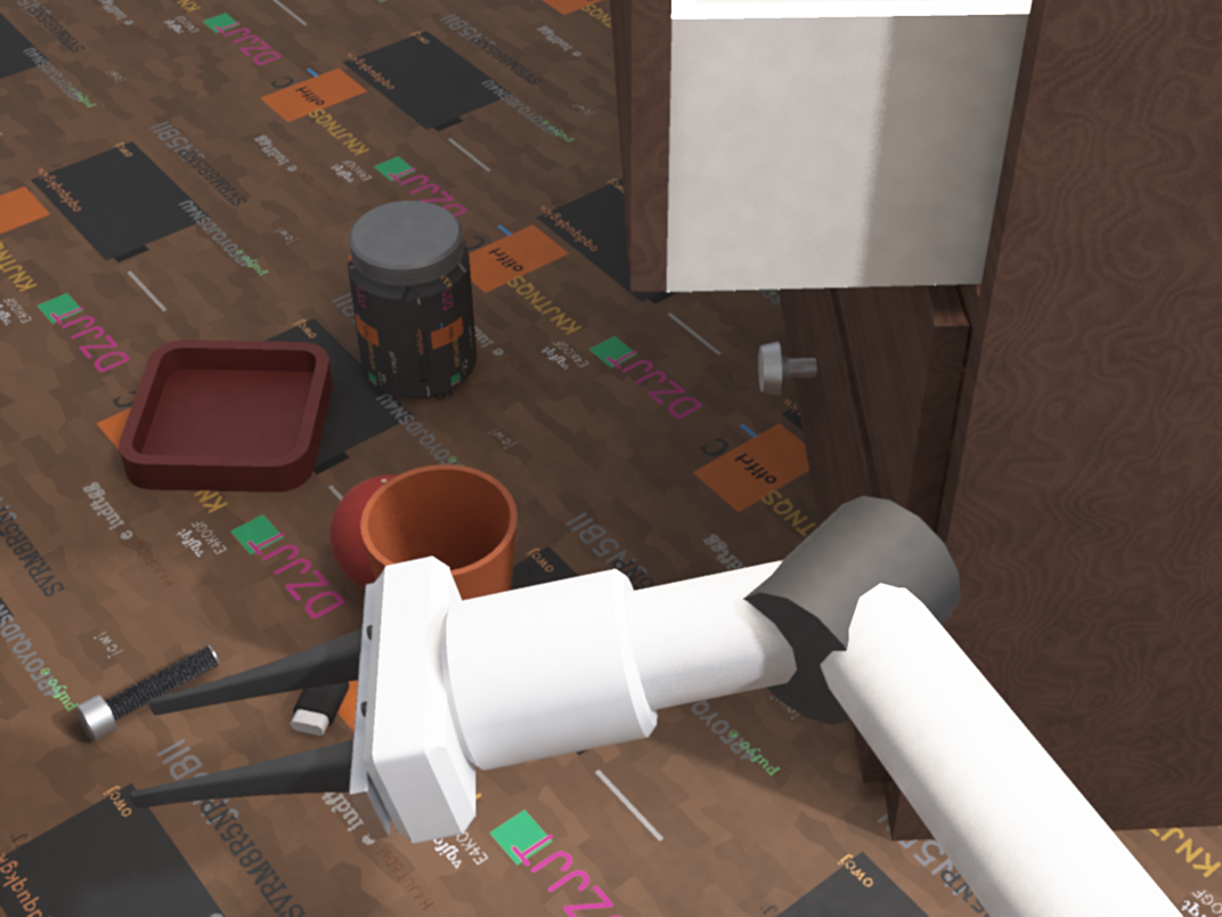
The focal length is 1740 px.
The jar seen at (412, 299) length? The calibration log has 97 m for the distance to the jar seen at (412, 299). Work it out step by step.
97 m can't be right, so I'll go by the picture.
Depth ≈ 96.6 cm
Opposite edges: (402, 201), (422, 397)
Size in pixels = sqrt((422 - 402)^2 + (397 - 201)^2) = 197 px
Real size = depth * size in pixels / focal length = 96.6 * 197 / 1740 = 10.9 cm
